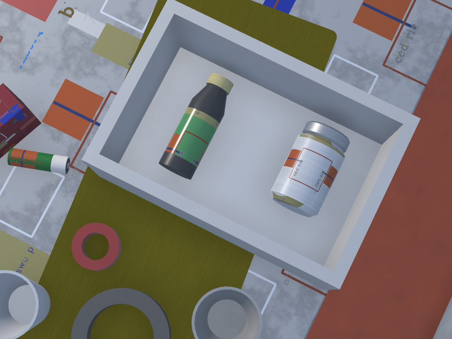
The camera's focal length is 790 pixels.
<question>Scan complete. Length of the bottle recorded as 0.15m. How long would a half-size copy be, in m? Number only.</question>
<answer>0.075</answer>
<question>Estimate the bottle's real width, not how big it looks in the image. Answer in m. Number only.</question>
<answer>0.05</answer>
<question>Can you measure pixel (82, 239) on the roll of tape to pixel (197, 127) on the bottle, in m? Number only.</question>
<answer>0.22</answer>
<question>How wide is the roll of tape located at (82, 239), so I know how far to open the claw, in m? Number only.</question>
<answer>0.067</answer>
